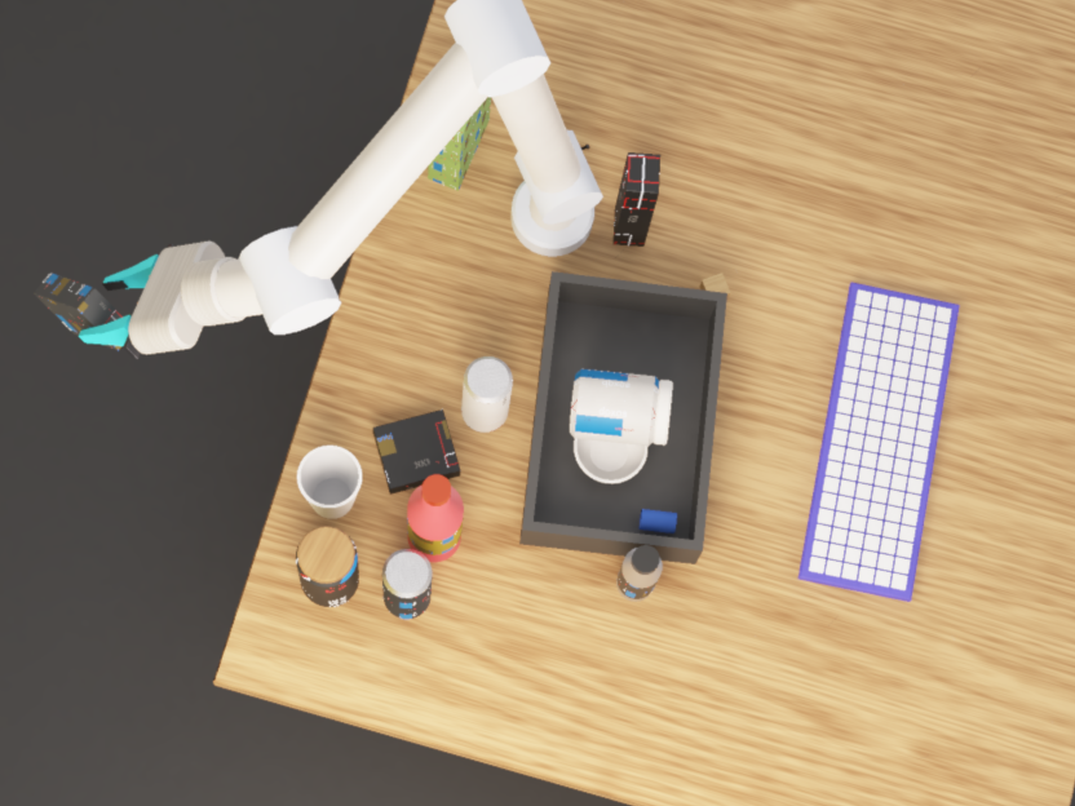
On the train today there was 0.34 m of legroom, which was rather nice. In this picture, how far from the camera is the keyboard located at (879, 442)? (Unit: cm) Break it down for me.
Actual span ≈ 12.9 cm
Opposite edges: (823, 432), (934, 451)
Apparent span = √((934 - 823)² + (451 - 432)²) = 113 px
Focal length ≈ 2530 px
Distance from the camera = focal length × actual span / apparent span = 2530 × 12.9 / 113 = 288.8 cm
